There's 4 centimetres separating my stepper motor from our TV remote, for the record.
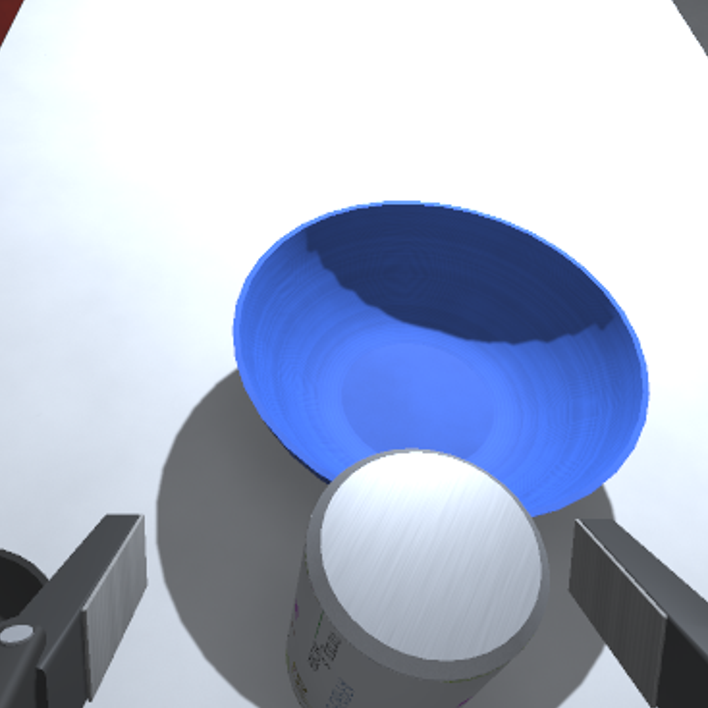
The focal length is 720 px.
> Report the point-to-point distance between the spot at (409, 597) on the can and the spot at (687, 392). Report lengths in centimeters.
28 centimetres
